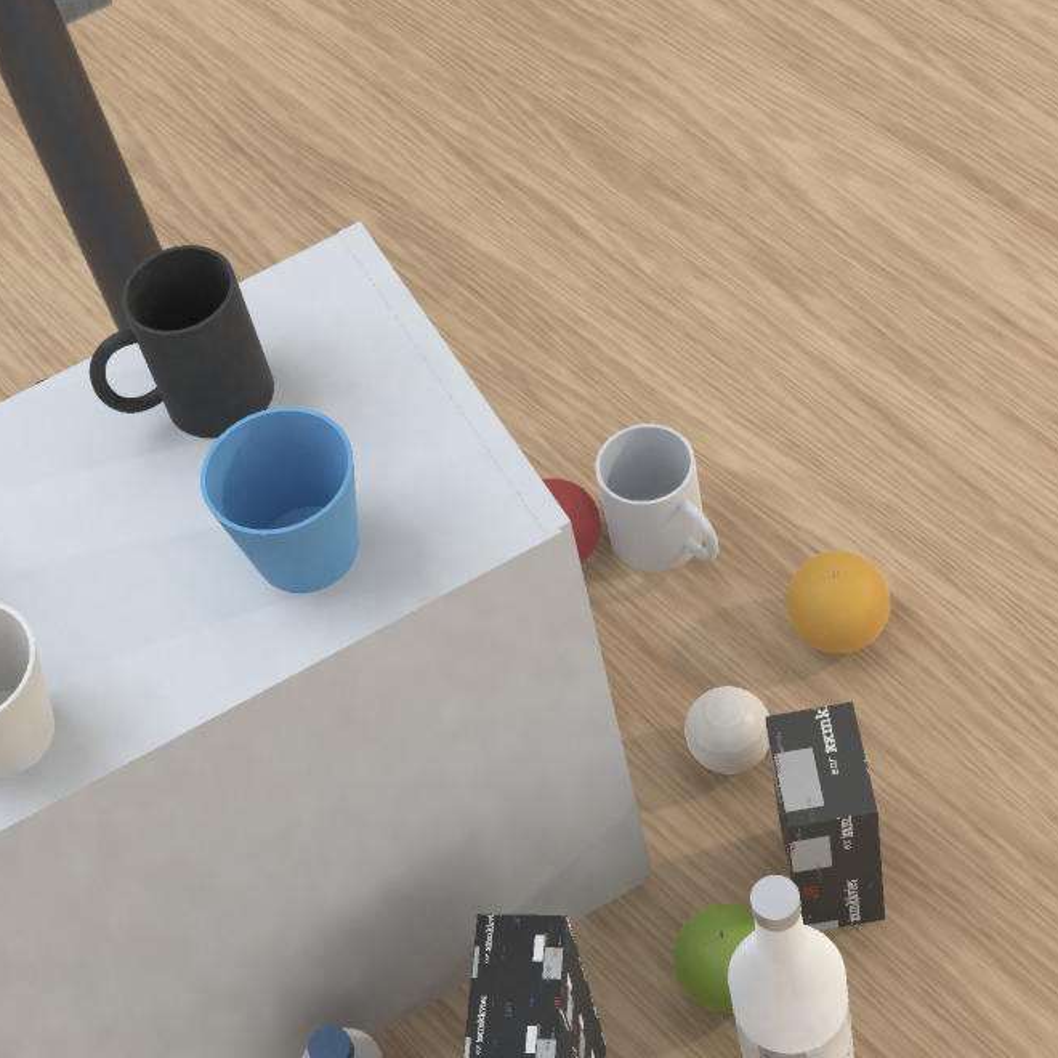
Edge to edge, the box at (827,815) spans 7cm.
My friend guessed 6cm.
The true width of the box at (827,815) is 7cm.
